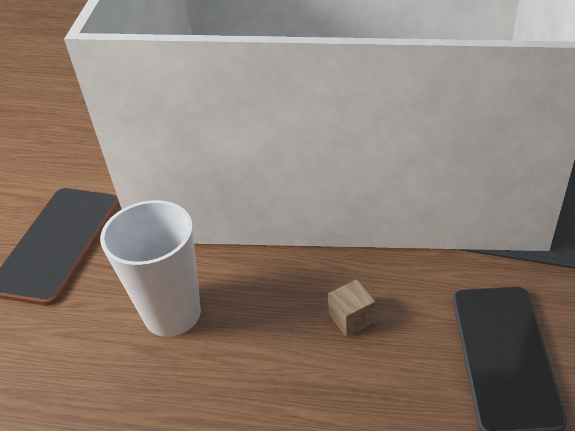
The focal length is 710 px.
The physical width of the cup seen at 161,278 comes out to 6 centimetres.
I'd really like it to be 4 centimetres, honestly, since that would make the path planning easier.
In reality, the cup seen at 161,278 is 6 centimetres wide.
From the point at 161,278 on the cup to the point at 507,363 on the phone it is 28 centimetres.
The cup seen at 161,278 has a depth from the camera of 54 centimetres.
